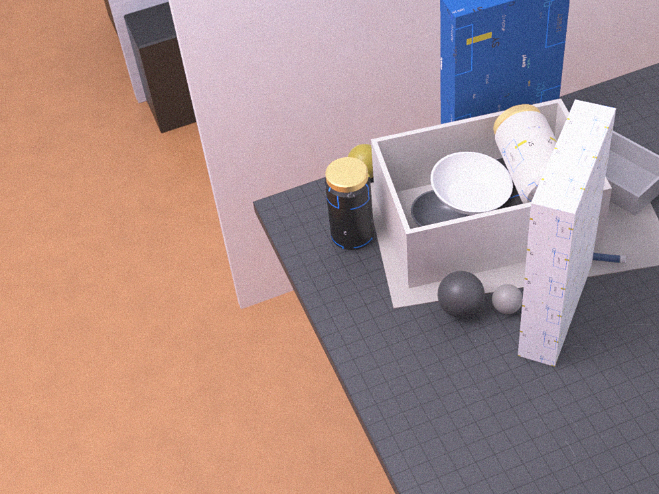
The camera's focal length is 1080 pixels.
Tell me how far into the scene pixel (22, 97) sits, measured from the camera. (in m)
2.96
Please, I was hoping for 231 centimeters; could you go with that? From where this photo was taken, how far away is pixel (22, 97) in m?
2.96
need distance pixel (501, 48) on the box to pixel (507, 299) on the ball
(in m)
0.38
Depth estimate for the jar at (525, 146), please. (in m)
1.55
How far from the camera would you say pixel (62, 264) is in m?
2.54
